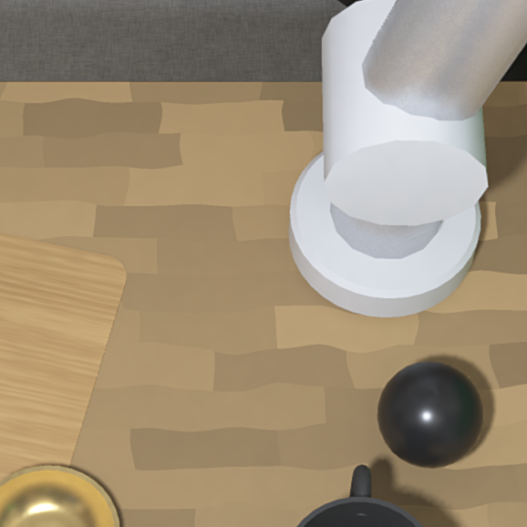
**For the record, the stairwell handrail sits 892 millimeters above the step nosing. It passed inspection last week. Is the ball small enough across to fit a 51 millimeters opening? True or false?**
False.

